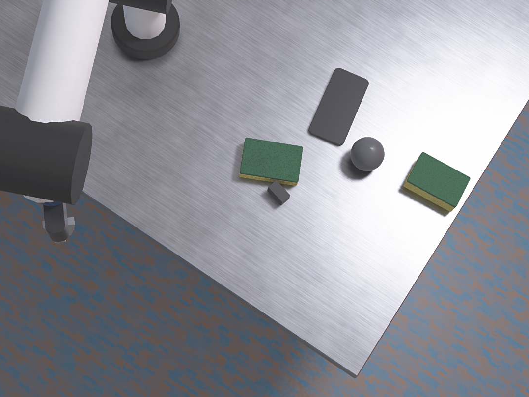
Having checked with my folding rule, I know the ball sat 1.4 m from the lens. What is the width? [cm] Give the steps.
Distance: about 140.0 cm (your figure)
Edge pixels: (350, 153), (384, 153)
Size in the image = 384 - 350 = 34 px
Focal length: about 950 px
Real size = distance * size in the image / focal length = 140.0 * 34 / 950 = 5.0 cm
